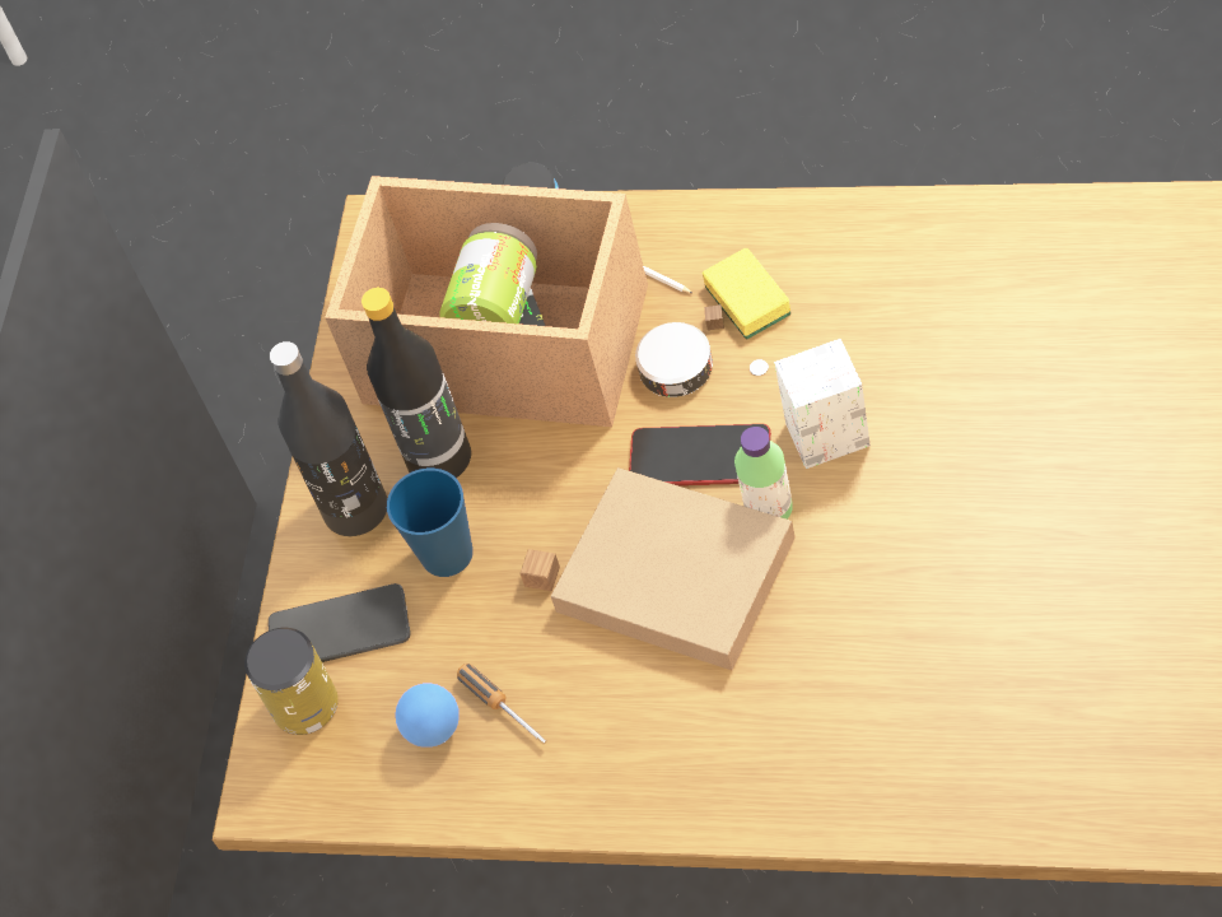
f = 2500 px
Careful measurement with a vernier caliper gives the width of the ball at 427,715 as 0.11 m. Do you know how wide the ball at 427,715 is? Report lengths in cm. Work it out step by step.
Real size ≈ 11.0 cm (from the question)
There's nothing to calculate: the width is 11.0 cm.
